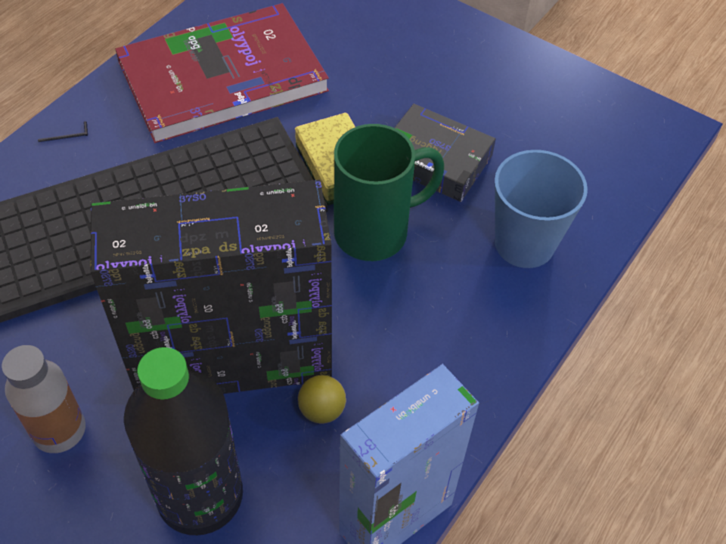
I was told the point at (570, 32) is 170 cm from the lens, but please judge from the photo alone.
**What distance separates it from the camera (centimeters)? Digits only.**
205.7

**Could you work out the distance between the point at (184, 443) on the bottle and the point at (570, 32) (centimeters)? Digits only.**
167.3

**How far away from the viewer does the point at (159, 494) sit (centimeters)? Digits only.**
68

